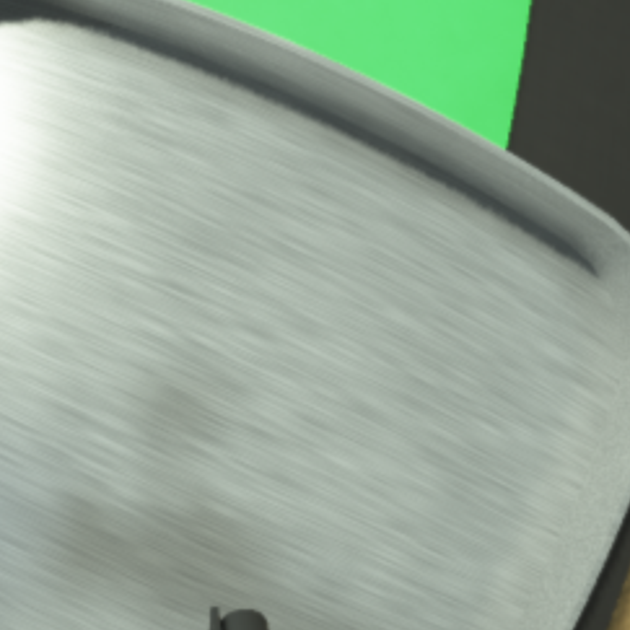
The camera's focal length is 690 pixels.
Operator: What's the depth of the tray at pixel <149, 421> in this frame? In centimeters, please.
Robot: 21
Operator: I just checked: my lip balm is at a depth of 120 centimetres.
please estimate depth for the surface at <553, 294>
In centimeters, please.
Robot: 24.3
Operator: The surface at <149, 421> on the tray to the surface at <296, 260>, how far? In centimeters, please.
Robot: 7
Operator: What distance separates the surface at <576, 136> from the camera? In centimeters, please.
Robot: 26.1
